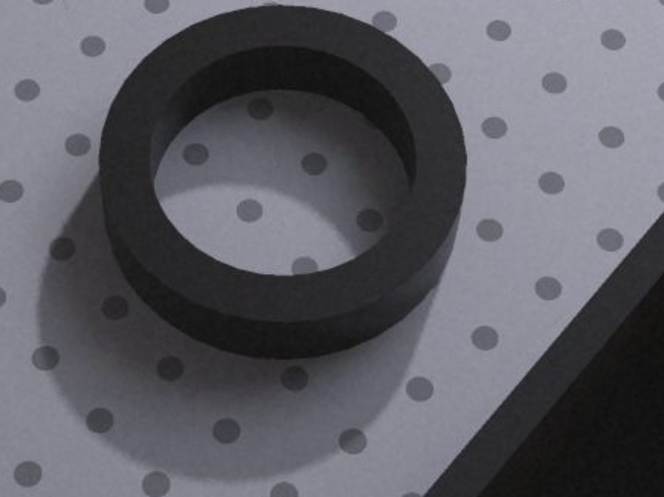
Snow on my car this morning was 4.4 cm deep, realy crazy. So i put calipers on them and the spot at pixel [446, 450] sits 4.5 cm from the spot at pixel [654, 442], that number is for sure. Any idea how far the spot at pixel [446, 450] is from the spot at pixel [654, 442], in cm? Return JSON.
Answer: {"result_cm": 4.5}
